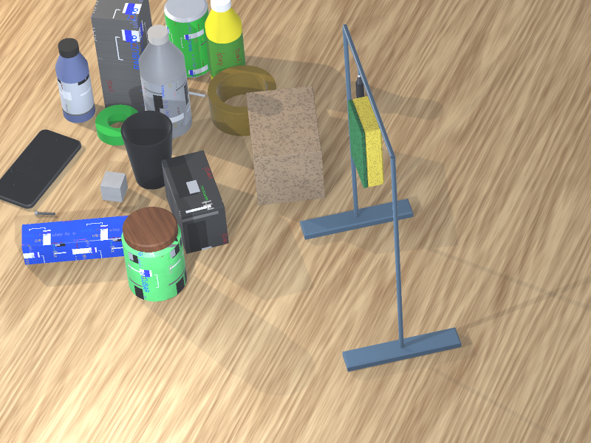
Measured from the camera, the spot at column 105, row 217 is 3.8m away.
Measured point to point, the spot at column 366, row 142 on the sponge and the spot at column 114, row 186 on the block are 0.5m apart.
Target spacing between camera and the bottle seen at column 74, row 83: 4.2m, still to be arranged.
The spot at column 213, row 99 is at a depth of 3.9m.
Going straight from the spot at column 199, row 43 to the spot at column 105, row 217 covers 0.3m.
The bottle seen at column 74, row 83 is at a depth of 3.9m.
